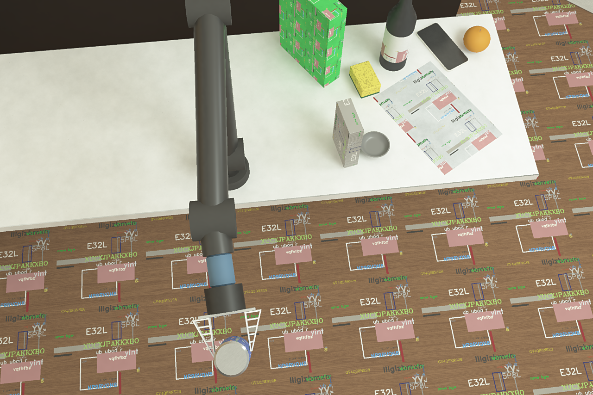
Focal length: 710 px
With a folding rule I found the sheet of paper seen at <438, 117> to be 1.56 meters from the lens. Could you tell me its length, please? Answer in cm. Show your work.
Depth ≈ 156.0 cm (from the question)
Edges: (403, 78), (473, 154)
Span in the image = sqrt((473 - 403)^2 + (154 - 78)^2) = 103 px
True span = depth * span in the image / focal length = 156.0 * 103 / 710 = 22.6 cm
